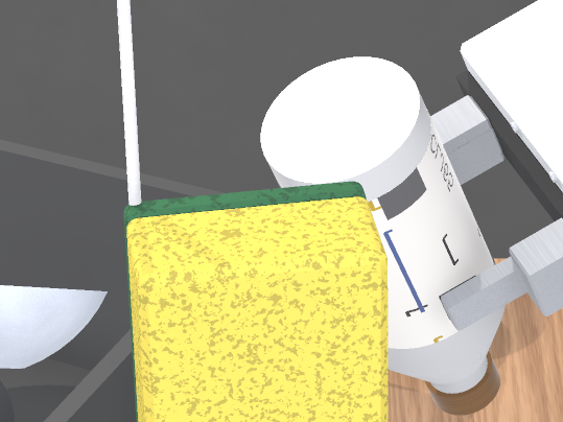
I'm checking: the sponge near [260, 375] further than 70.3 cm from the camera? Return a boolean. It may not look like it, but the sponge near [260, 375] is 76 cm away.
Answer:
True.
